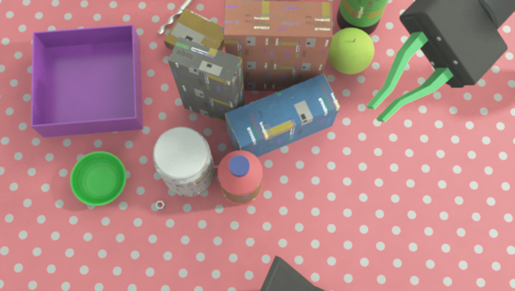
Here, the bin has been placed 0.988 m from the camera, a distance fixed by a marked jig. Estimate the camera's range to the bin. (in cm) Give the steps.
Depth = 98.8 cm (given)
There's nothing to calculate: the depth is 98.8 cm.
